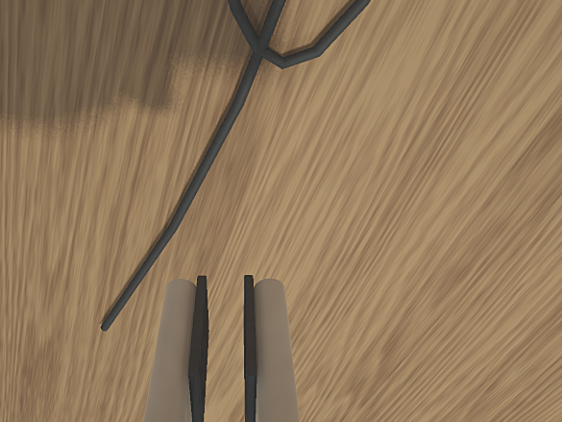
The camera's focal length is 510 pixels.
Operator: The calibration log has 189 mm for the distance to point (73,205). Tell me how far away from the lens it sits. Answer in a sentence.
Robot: The stated value is 189 mm.
